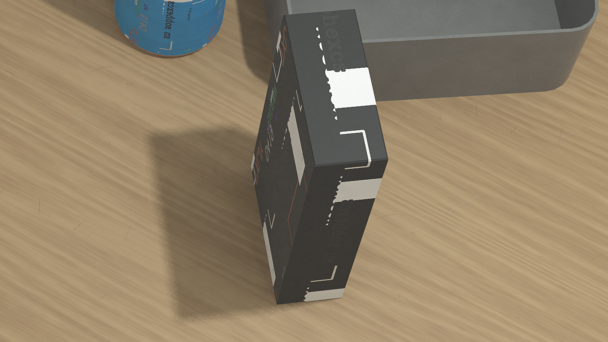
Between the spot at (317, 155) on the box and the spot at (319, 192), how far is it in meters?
~0.031 meters
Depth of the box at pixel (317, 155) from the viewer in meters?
~0.982 meters
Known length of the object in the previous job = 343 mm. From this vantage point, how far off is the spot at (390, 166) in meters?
~1.175 meters
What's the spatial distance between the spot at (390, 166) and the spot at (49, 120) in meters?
~0.201 meters
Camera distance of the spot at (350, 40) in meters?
~1.016 meters
